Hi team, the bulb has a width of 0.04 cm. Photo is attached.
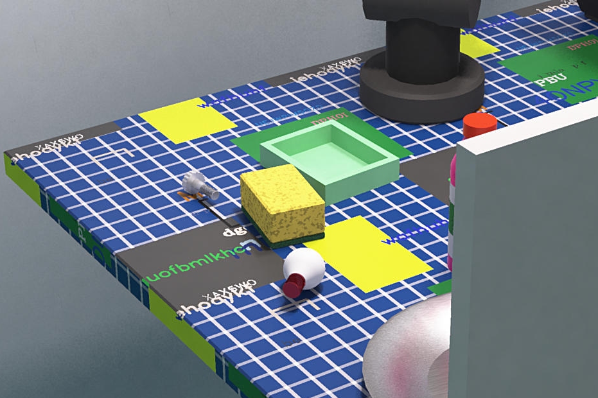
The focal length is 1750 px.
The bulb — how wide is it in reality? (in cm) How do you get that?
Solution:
0.04 cm can't be right, so I'll go by the picture.
Depth ≈ 157.4 cm
Edges: (283, 272), (323, 273)
Span in pixels = √((323 − 283)² + (273 − 272)²) = 40 px
Actual span = depth × span in pixels ÷ focal length = 157.4 × 40 ÷ 1750 = 3.6 cm
